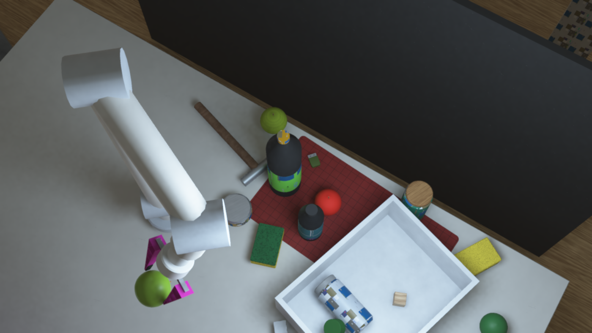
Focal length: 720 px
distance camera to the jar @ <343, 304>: 70in
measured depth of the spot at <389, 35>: 75.5in
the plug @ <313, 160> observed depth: 78.3in
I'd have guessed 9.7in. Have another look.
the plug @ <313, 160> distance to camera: 78.3in
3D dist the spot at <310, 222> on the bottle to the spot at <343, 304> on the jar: 8.6in
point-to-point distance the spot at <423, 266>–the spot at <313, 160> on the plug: 16.2in
